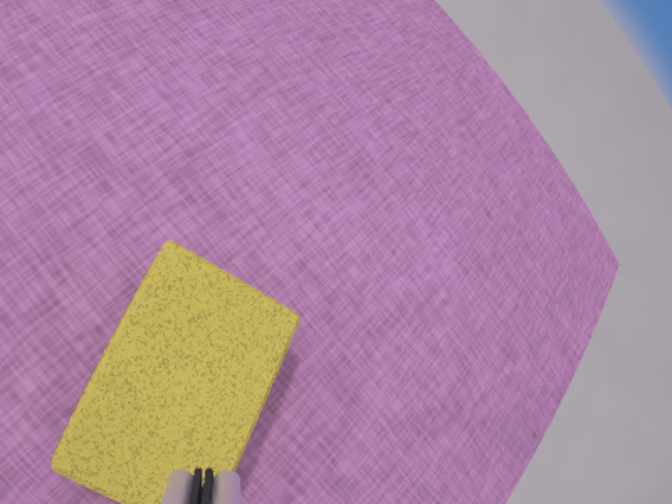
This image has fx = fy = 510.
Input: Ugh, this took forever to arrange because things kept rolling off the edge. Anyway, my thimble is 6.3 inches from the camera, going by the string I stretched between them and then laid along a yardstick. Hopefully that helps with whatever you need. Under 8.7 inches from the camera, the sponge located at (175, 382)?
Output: Yes.
